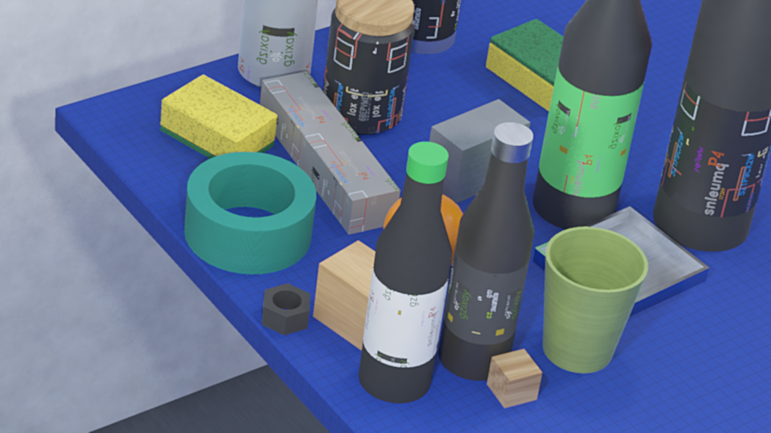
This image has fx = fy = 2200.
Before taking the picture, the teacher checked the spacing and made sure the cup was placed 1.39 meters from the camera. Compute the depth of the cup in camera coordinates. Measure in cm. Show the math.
Distance ≈ 139.0 cm (from the question)
No estimate is needed, so the answer is 139.0 cm.
